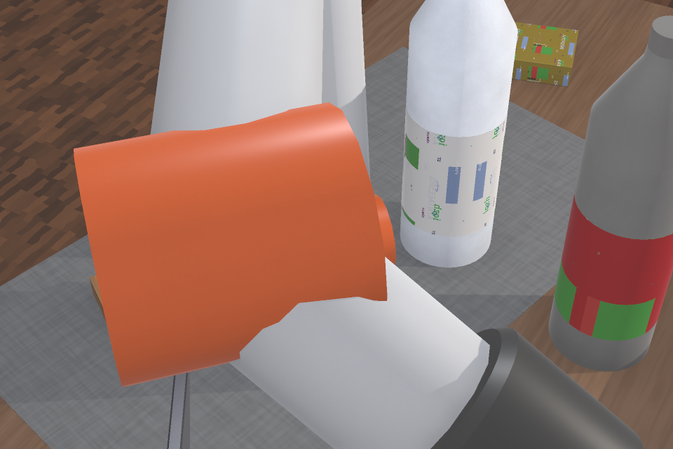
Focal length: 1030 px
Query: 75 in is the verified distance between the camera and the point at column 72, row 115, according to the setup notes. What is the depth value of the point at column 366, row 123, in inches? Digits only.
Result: 24.3
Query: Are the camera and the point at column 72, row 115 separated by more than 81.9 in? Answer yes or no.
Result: no
